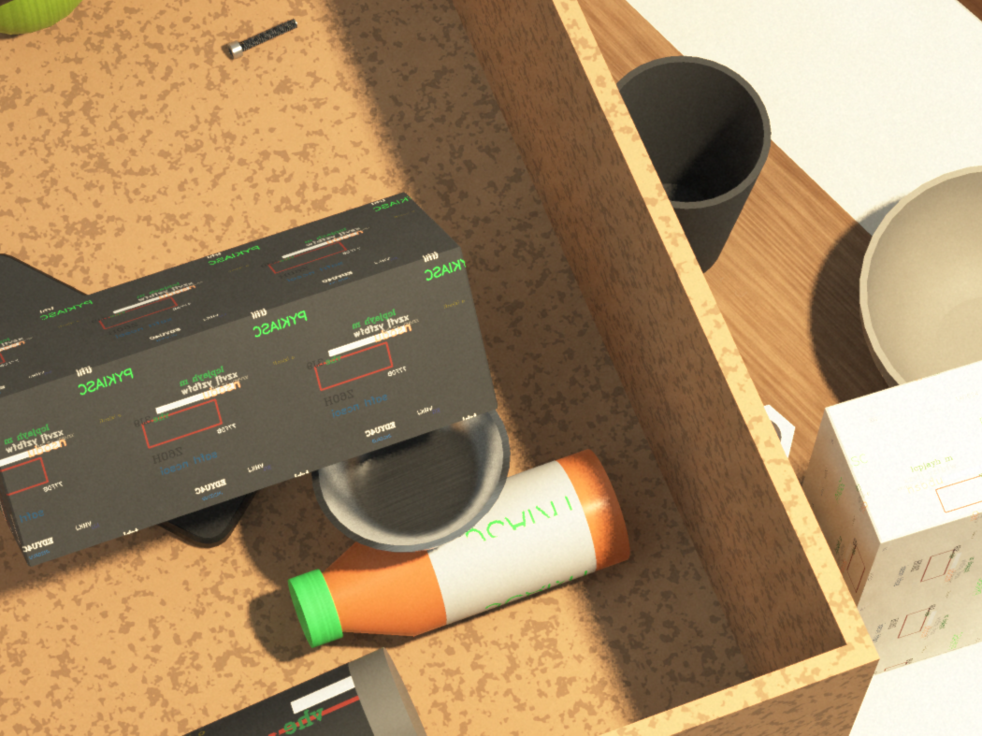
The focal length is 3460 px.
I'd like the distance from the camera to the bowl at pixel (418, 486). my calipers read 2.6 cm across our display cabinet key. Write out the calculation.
Actual size ~ 7.5 cm
Edge pixels: (332, 523), (509, 463)
Size in the image = sqrt((509 - 332)**2 + (523 - 463)**2) = 187 px
Distance from the camera = focal length * actual size / size in the image = 3460 * 7.5 / 187 = 138.8 cm
